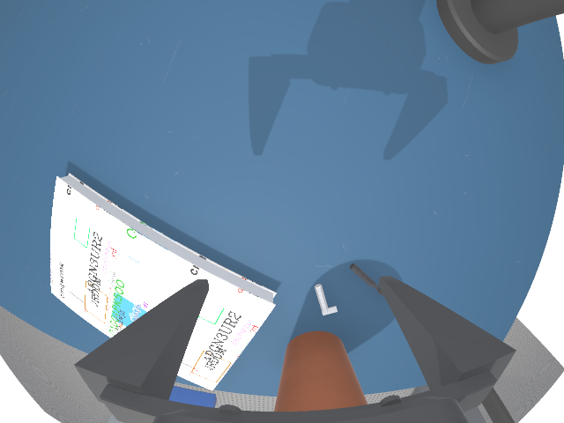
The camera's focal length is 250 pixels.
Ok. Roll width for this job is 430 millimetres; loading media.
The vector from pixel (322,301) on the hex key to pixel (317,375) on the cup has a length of 65 millimetres.
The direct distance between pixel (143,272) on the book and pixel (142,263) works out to 9 millimetres.
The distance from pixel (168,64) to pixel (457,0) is 242 millimetres.
